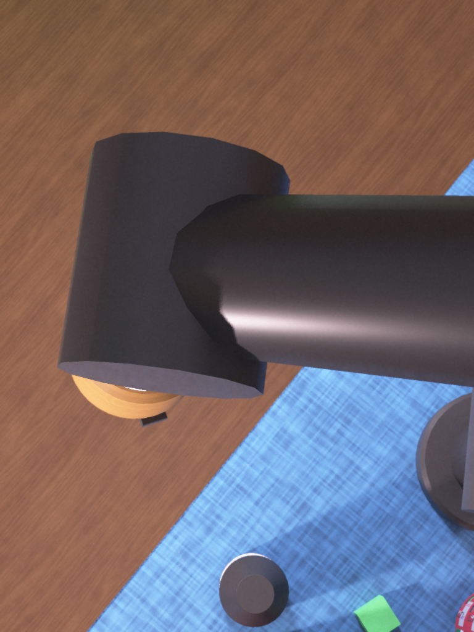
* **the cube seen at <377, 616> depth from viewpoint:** 106 cm
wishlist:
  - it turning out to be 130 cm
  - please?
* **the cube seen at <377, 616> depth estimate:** 106 cm
